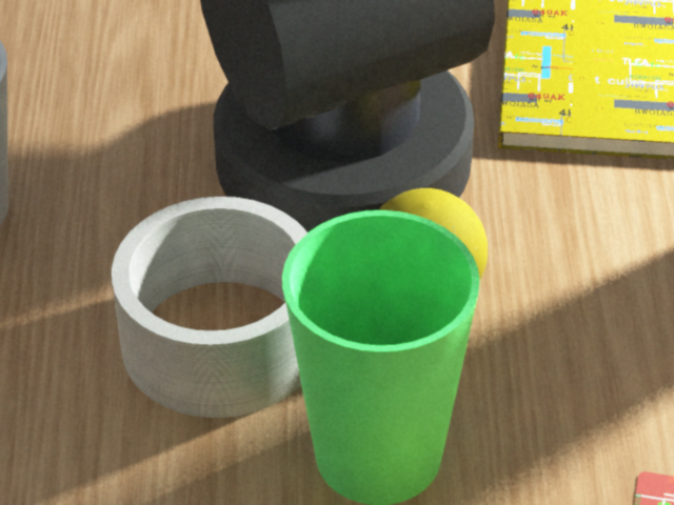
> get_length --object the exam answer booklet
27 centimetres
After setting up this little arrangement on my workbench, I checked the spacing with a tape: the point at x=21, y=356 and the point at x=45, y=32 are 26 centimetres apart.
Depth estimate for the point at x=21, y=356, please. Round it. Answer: 92 centimetres
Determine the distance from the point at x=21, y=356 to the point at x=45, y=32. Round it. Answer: 26 centimetres
